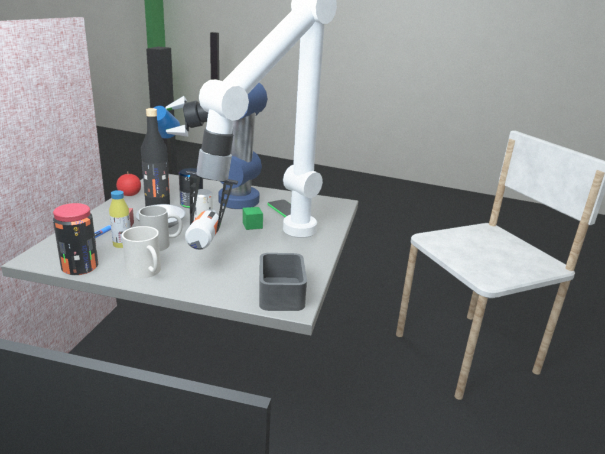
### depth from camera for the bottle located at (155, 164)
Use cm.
149.8 cm.

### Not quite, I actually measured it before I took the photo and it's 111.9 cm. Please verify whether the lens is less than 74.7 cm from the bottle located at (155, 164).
No.

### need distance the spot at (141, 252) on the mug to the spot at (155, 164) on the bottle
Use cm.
31.2 cm.

